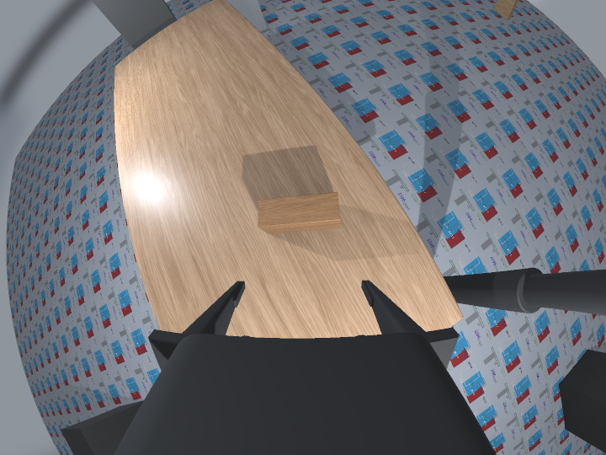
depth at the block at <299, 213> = 39 cm
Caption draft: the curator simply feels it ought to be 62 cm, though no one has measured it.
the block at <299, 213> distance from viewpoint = 39 cm
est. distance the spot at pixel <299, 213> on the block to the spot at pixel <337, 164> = 14 cm
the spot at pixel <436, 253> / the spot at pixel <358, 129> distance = 84 cm
